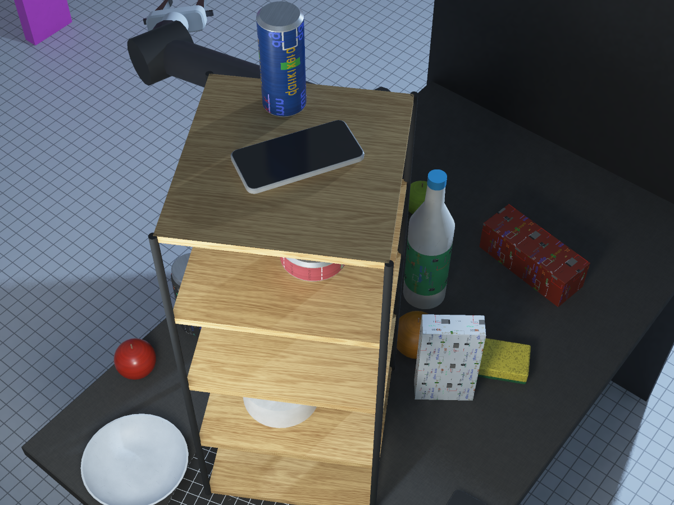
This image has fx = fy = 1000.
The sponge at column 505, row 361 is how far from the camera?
1676 millimetres
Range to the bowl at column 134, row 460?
1584 millimetres
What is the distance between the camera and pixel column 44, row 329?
2509 millimetres
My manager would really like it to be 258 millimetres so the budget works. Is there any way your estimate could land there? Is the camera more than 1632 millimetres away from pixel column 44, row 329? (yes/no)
yes
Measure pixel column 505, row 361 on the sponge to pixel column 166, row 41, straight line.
777 millimetres
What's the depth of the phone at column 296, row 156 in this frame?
1144 millimetres
